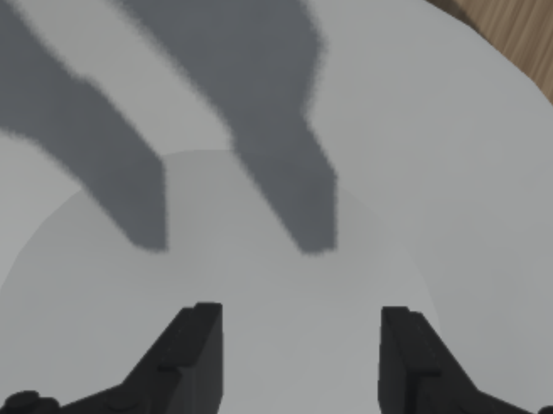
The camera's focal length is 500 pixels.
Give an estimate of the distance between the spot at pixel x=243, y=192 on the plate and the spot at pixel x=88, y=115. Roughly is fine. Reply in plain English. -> Straight line: 5 cm.
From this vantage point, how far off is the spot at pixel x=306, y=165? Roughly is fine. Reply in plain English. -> Around 15 cm.
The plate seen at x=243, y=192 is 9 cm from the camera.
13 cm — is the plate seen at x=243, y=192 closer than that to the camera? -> yes
